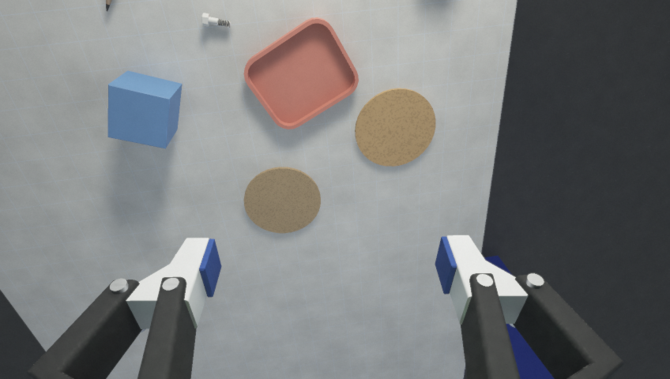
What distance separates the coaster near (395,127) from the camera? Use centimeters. 42.2
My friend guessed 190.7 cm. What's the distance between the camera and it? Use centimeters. 42.2
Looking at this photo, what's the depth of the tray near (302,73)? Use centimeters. 38.2
